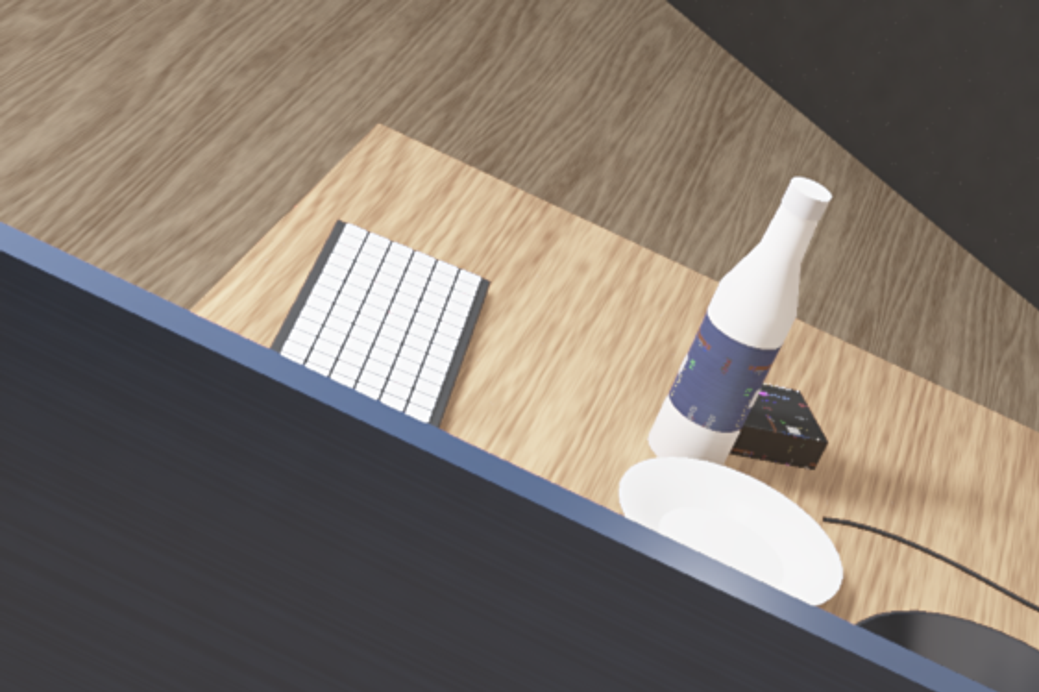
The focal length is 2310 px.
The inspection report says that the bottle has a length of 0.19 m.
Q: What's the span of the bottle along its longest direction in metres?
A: 0.19 m
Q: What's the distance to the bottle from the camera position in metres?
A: 1.39 m
